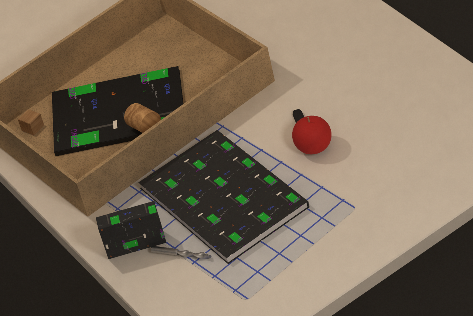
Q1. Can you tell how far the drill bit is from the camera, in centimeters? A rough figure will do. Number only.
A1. 272

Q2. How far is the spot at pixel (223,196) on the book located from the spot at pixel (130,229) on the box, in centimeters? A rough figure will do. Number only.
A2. 16

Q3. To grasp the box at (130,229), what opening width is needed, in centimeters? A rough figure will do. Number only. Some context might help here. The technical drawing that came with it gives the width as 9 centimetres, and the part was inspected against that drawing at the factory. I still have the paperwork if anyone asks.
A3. 9

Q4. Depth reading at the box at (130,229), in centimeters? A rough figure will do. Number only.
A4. 263

